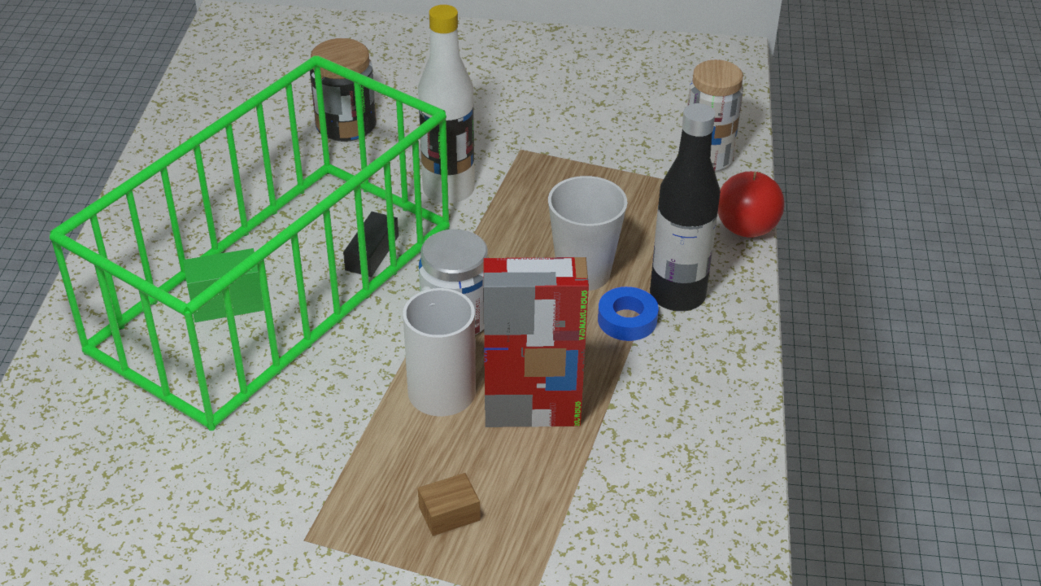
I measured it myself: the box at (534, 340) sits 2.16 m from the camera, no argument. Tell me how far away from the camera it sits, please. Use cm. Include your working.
Distance from the camera = 216.0 cm (from the question)
So the depth is 216.0 cm.
